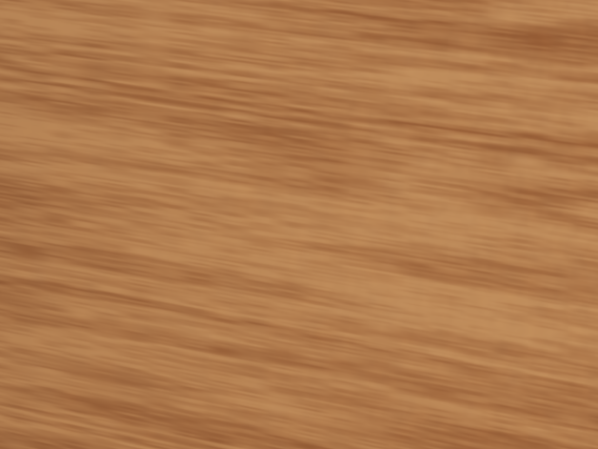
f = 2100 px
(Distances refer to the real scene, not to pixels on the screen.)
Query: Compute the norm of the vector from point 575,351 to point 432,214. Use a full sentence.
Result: Going straight from point 575,351 to point 432,214 covers 0.031 meters.
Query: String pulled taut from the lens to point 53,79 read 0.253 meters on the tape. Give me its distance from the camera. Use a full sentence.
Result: In camera coordinates, point 53,79 has a depth of 0.253 meters.
